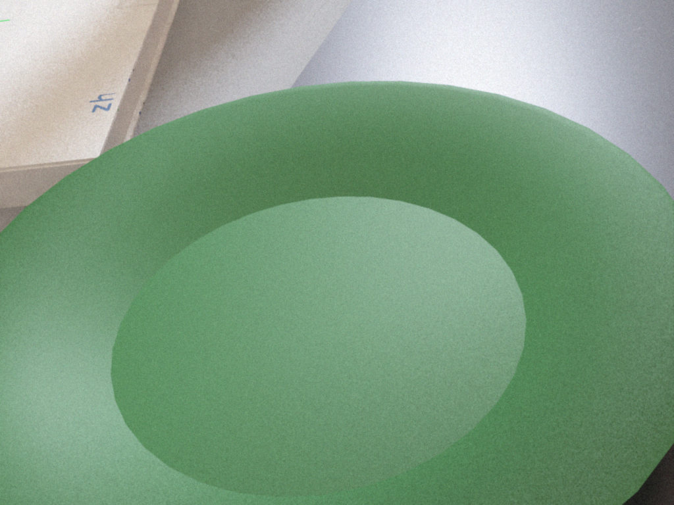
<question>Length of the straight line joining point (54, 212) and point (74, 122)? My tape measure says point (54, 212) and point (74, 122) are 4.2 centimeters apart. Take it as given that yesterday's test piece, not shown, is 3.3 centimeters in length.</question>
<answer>4.2 centimeters.</answer>
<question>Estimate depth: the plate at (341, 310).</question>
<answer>About 17.4 centimeters.</answer>
